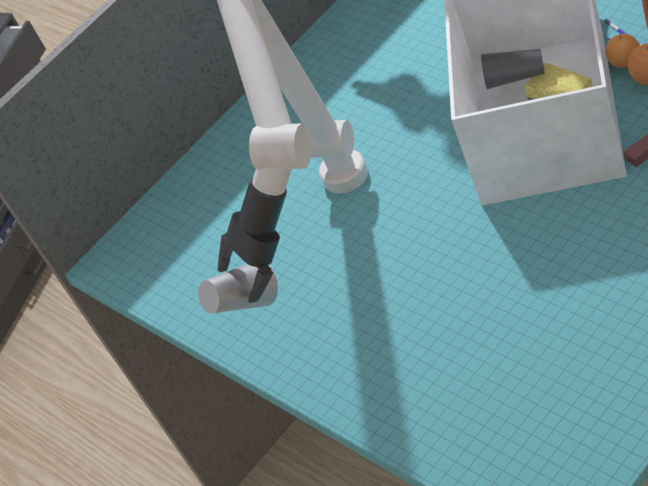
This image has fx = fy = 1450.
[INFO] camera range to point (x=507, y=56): 2.68 m.
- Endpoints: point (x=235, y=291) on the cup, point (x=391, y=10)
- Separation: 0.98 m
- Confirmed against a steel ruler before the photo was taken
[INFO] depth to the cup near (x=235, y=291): 2.26 m.
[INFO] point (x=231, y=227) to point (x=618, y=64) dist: 0.87 m.
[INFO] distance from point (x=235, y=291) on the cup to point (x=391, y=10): 0.98 m.
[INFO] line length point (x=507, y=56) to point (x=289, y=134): 0.7 m.
